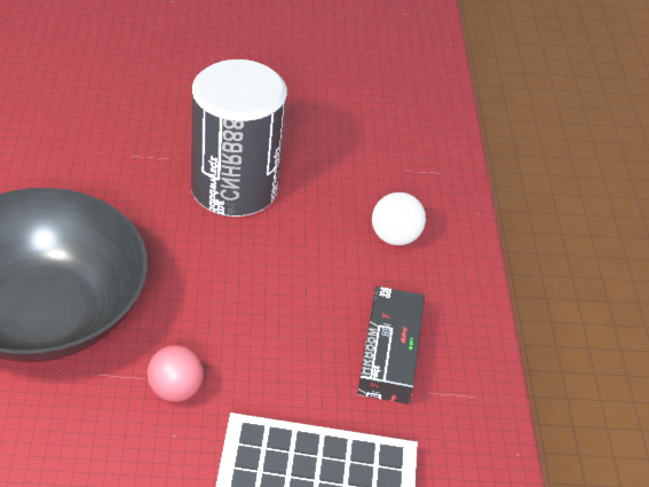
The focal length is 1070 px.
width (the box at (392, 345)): 0.04 meters
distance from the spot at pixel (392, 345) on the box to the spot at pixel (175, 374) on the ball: 0.16 meters
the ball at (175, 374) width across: 0.04 meters
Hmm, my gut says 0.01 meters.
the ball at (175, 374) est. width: 0.04 meters
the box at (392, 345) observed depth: 0.78 meters
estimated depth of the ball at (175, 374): 0.74 meters
